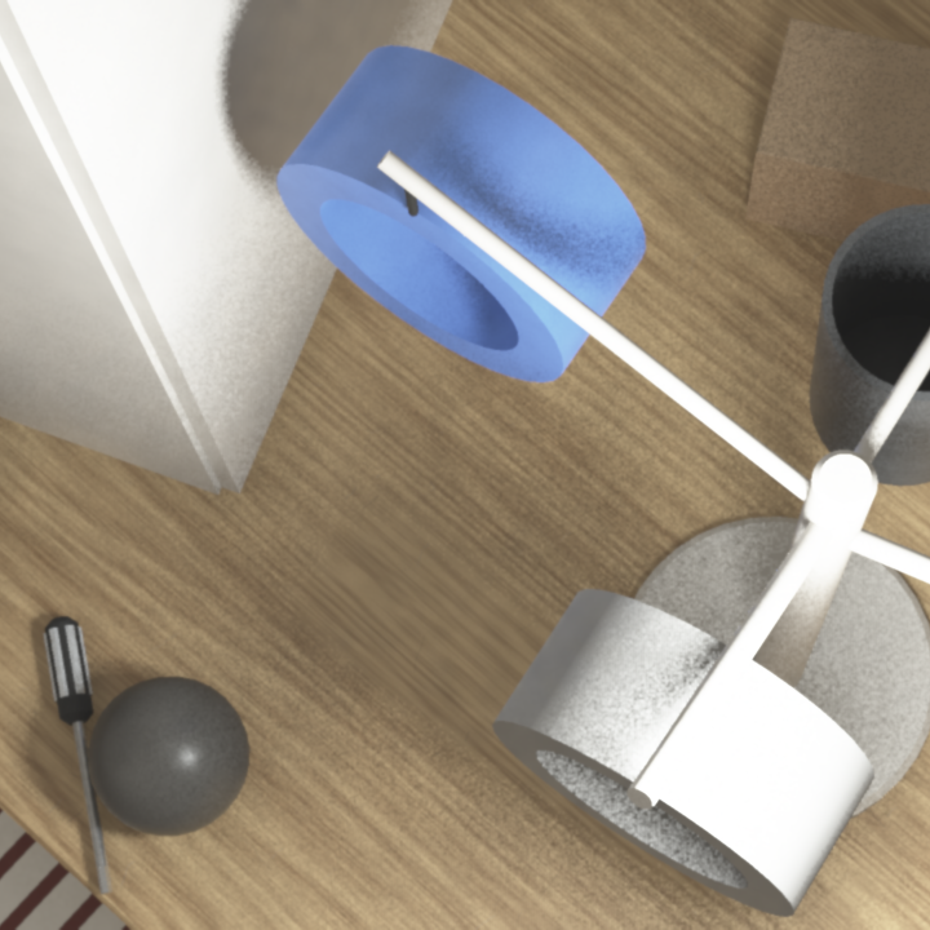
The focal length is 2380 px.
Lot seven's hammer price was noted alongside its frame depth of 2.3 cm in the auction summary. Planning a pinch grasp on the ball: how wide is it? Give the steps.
Distance from the camera ≈ 88.5 cm
Endpoints: (88, 756), (248, 756)
Size in pixels = 248 - 88 = 160 px
Physical size = distance from the camera · size in pixels / focal length = 88.5 · 160 / 2380 = 5.9 cm
